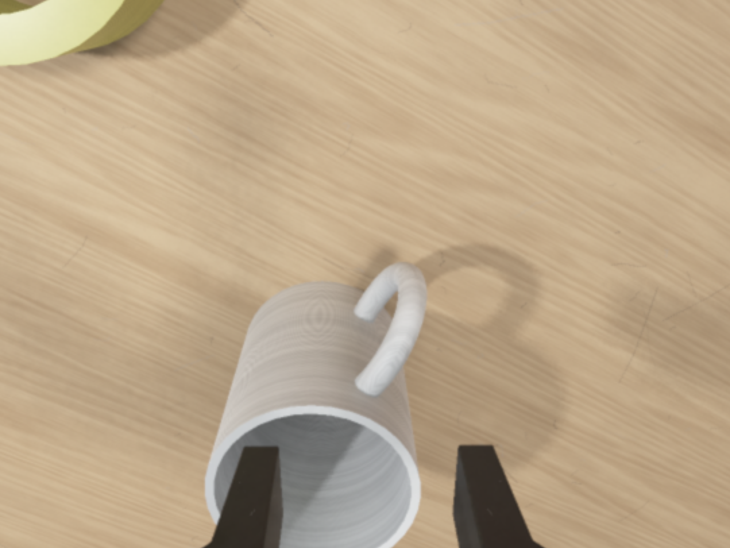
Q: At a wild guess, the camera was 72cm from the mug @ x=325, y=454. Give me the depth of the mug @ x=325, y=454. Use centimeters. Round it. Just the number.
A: 28
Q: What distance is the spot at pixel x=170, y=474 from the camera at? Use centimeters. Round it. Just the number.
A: 33
